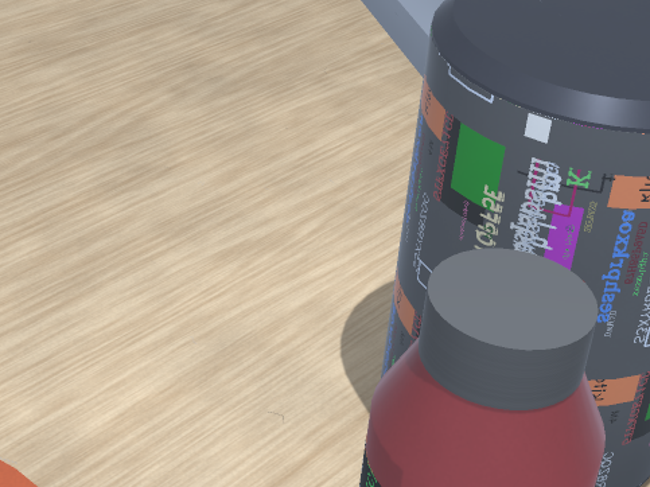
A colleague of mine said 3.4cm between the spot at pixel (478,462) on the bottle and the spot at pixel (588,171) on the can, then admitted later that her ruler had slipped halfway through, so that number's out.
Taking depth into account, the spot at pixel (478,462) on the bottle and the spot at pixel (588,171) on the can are 6.6cm apart.
